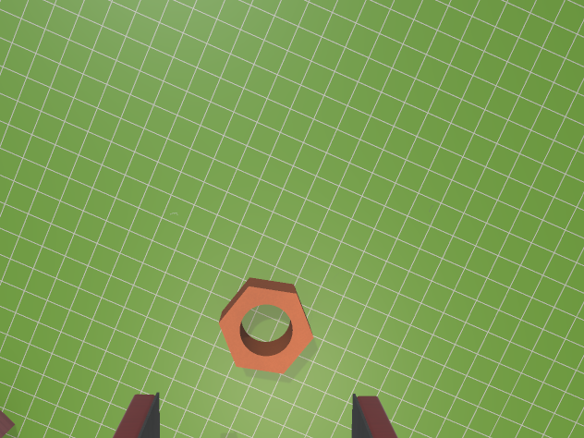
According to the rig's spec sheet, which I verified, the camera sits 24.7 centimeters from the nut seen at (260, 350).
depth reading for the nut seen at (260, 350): 24.7 centimeters
